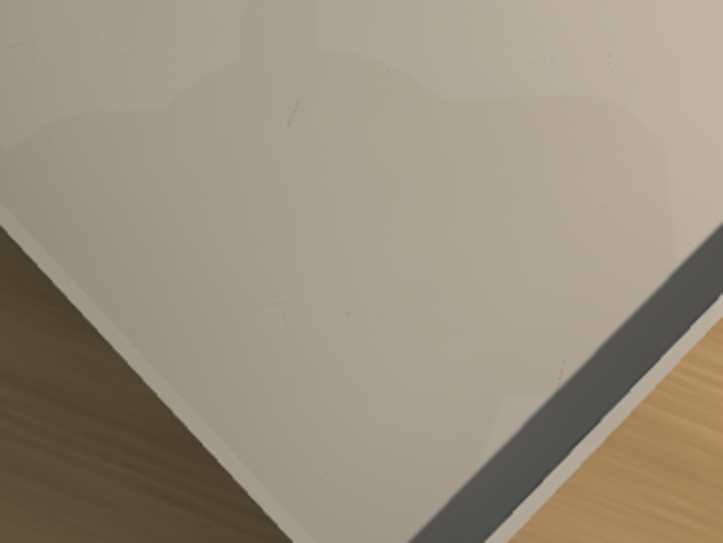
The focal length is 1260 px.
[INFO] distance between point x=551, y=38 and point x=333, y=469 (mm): 129
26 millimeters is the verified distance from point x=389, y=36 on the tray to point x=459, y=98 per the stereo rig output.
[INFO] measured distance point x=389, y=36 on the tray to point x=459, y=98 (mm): 26
